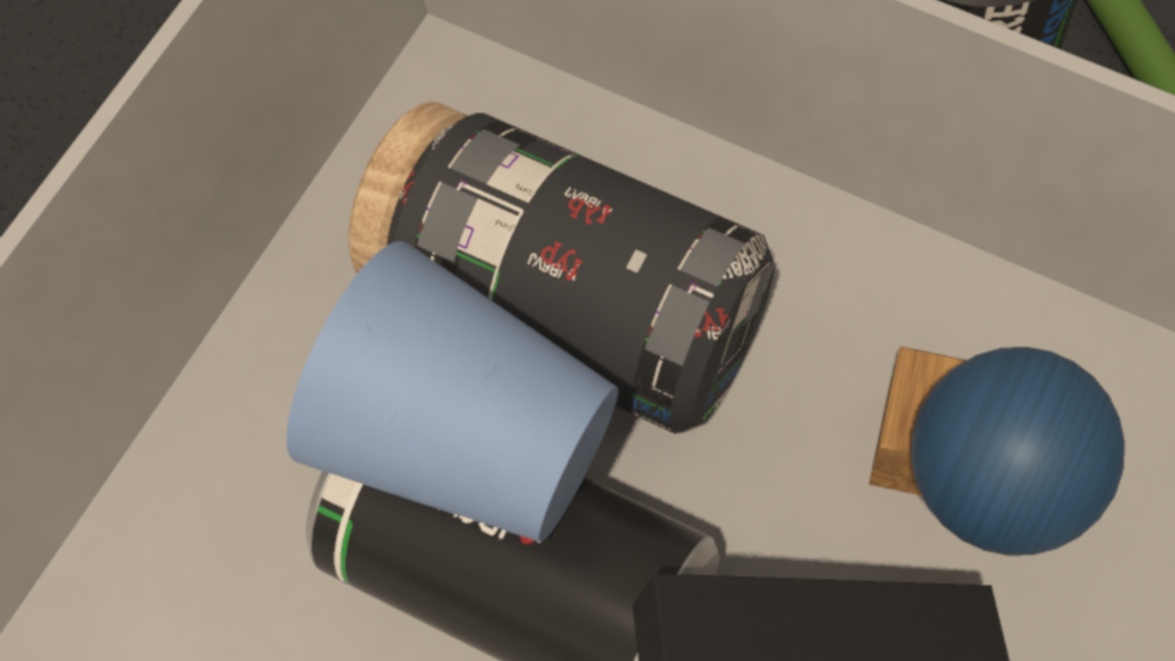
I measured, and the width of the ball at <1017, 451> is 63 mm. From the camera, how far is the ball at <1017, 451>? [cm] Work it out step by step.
Actual size = 6.3 cm, as given
Endpoints: (912, 451), (1123, 451)
Size in the image = 1123 − 912 = 211 px
Focal length ≈ 1470 px
Distance = focal length × actual size ÷ size in the image = 1470 × 6.3 ÷ 211 = 43.9 cm
